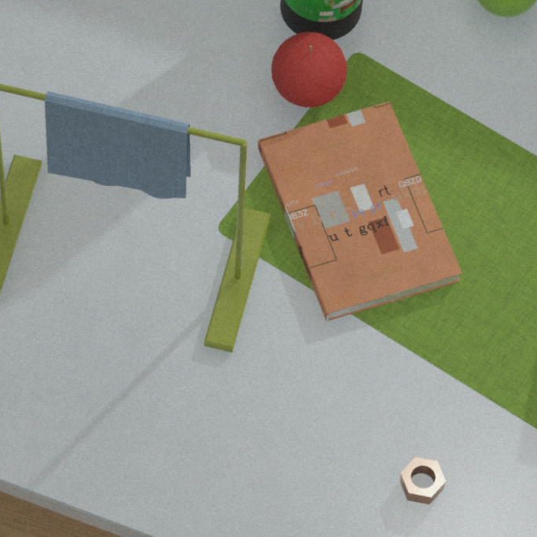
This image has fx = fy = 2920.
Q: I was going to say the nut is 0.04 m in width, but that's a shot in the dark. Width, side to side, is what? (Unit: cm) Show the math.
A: Distance ≈ 286.5 cm
Endpoints: (400, 476), (443, 485)
Span in pixels = √((443 − 400)² + (485 − 476)²) = 44 px
Real span = distance × span in pixels ÷ focal length = 286.5 × 44 ÷ 2920 = 4.3 cm
